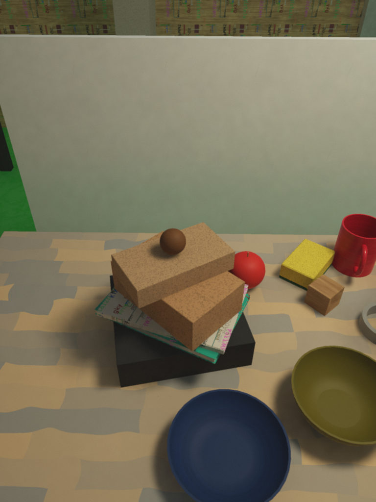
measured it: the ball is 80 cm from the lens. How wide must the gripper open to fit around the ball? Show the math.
Depth ~ 80.0 cm (given)
Edges: (159, 241), (185, 241)
Span in the image = 185 - 159 = 26 px
Focal length ~ 410 px
Actual span = depth * span in the image / focal length = 80.0 * 26 / 410 = 5.1 cm
